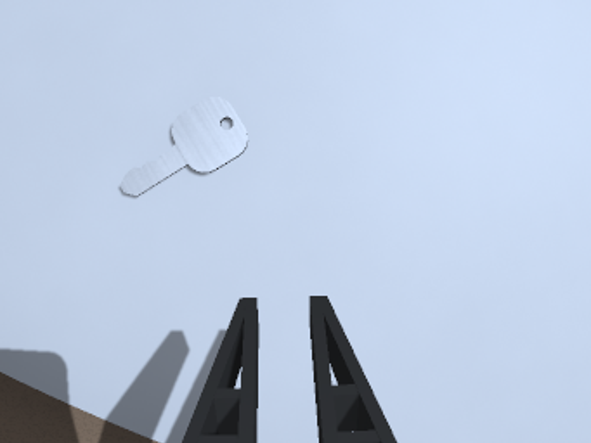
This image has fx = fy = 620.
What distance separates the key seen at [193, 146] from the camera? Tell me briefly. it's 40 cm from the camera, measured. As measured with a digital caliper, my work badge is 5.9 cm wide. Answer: No need to estimate: it's 40 cm.
